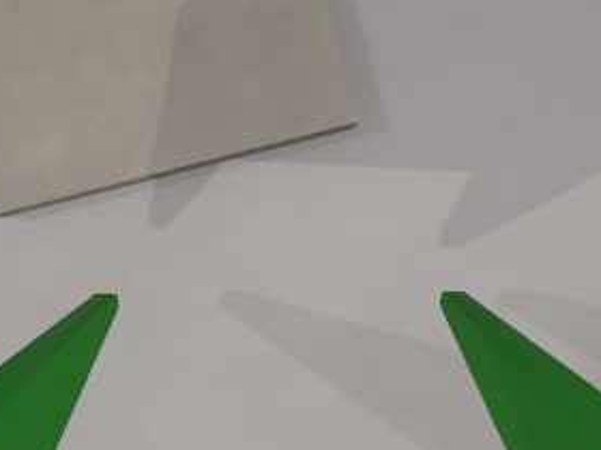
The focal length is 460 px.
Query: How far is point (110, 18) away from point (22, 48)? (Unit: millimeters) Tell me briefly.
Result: They're about 27 millimetres apart.
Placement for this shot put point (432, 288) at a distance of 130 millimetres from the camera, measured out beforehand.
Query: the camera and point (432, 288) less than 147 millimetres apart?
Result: Yes
